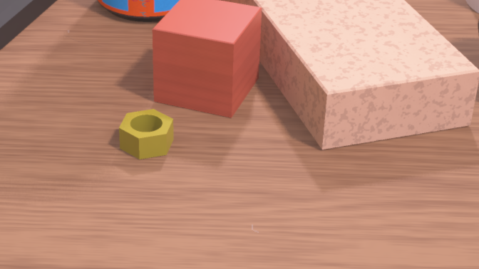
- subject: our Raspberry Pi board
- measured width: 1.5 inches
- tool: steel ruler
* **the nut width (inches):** 0.8
